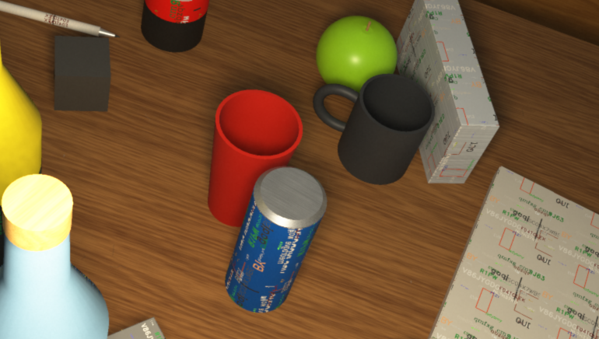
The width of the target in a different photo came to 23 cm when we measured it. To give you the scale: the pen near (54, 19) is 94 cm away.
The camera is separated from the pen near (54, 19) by 94 cm.
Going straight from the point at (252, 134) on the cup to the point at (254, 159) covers 8 cm.
